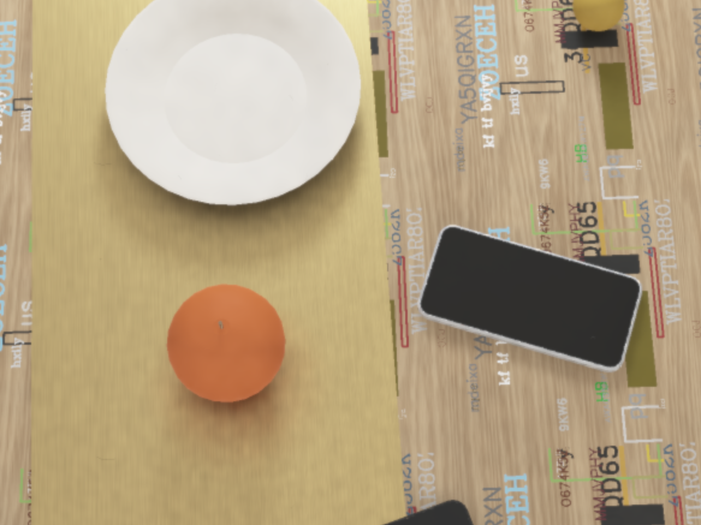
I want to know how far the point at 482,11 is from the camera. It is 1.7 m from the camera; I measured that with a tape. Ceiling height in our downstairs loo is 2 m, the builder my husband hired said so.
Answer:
1.7 m
